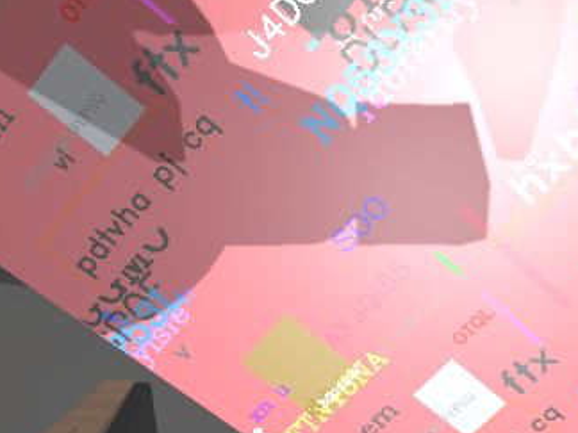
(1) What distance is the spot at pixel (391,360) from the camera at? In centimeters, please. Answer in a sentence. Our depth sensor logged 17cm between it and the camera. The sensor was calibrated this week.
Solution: You said it's 17cm.
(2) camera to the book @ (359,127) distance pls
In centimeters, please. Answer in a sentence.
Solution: The camera is 15.4cm from the book @ (359,127).
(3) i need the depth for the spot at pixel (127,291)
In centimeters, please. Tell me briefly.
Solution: 17cm from the camera.
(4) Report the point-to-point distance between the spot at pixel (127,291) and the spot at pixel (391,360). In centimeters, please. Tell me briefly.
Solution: Straight line: 5.9cm.
